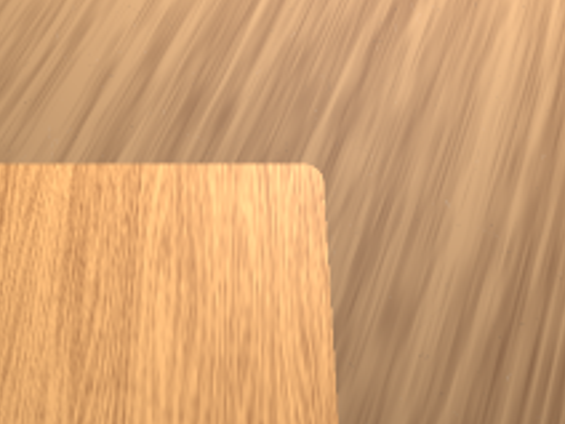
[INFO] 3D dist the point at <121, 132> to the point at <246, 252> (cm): 9.5
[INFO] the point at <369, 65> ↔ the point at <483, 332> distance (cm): 15.8
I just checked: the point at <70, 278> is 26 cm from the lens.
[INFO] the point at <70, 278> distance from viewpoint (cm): 26
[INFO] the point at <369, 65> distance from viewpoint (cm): 34.3
